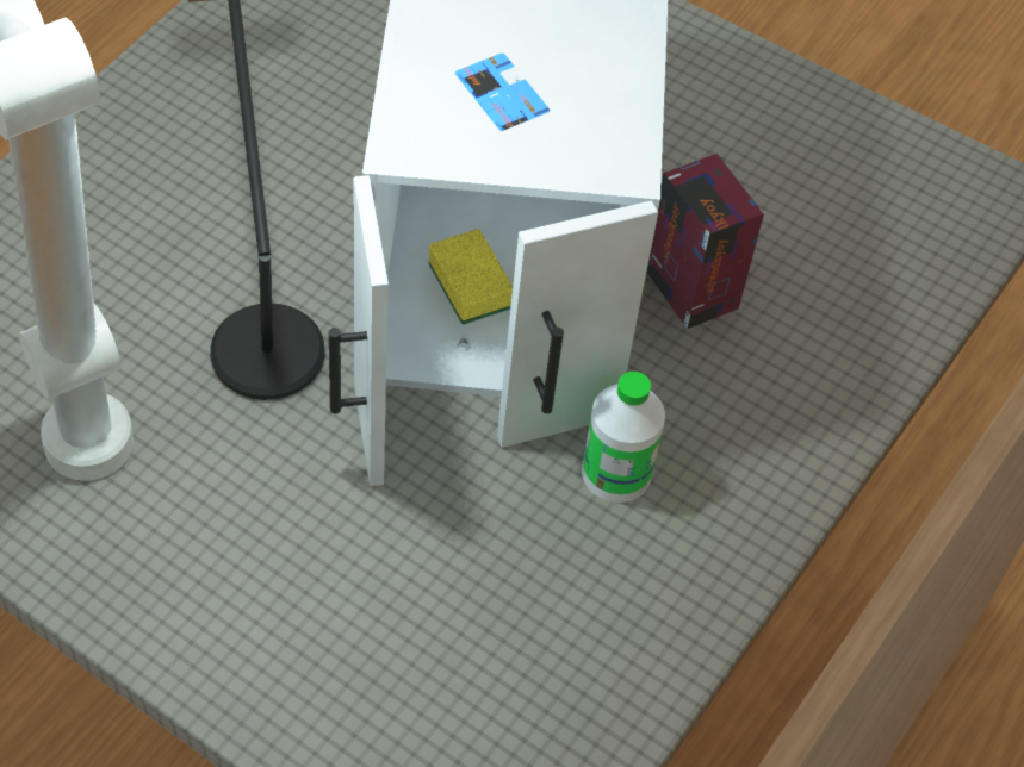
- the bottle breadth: 0.07 meters
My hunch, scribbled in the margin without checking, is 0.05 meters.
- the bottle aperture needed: 0.07 meters
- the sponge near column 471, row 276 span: 0.1 meters
